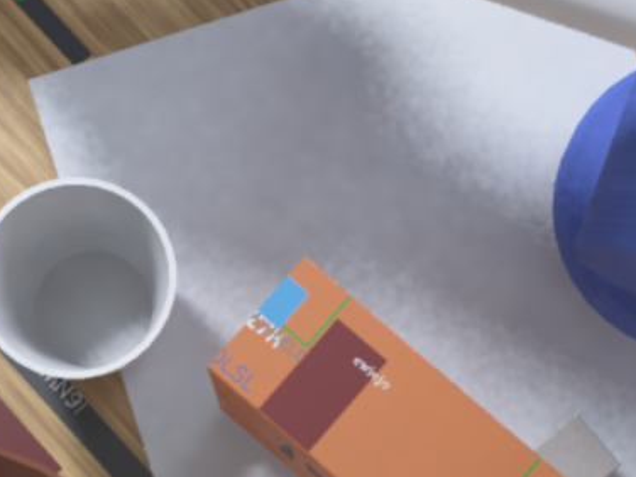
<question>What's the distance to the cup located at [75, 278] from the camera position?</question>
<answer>123.5 centimeters from the camera.</answer>
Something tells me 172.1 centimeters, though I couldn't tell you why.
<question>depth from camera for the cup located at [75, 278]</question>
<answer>123.5 centimeters.</answer>
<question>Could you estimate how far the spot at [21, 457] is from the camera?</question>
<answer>Its depth is about 117.9 centimeters.</answer>
